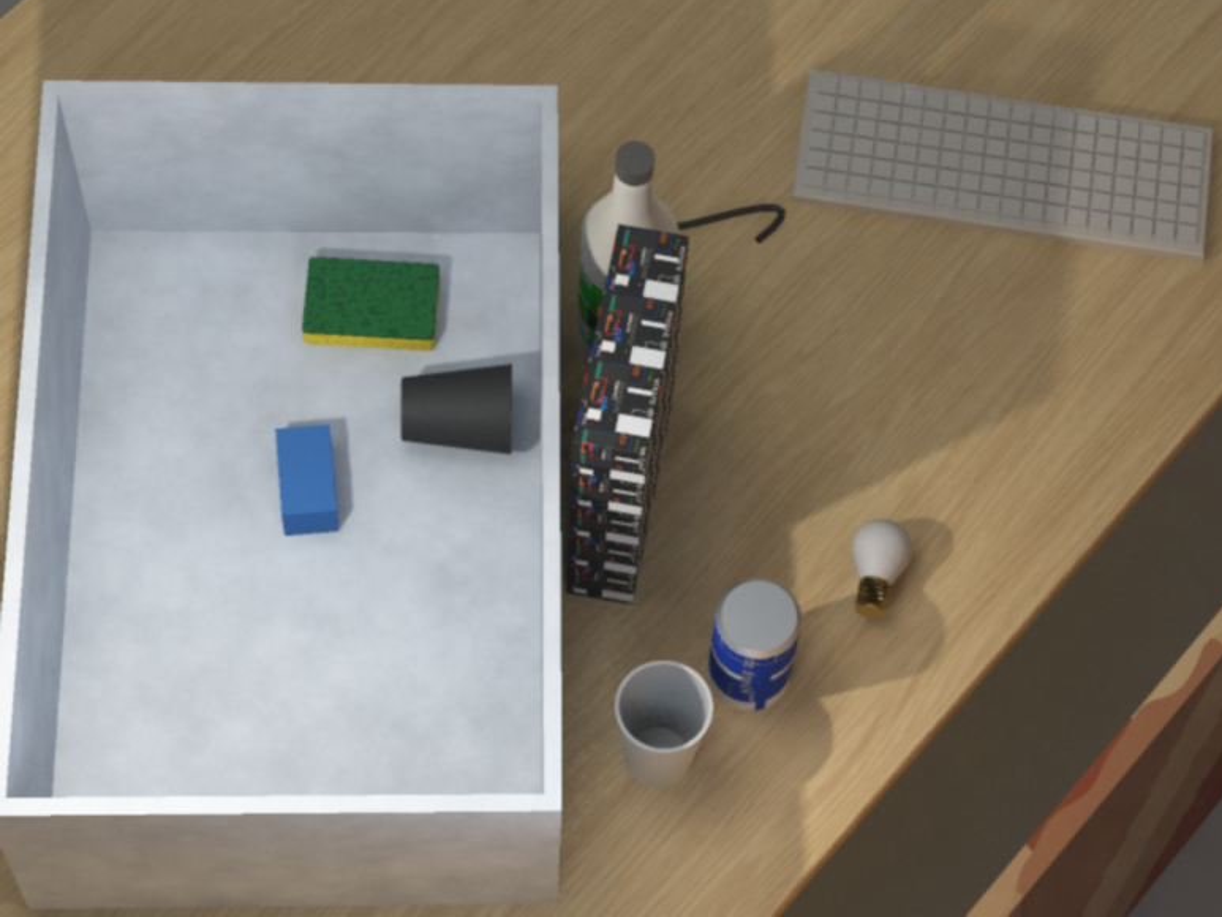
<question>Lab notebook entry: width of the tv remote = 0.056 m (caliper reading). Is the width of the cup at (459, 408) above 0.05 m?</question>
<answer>Yep.</answer>
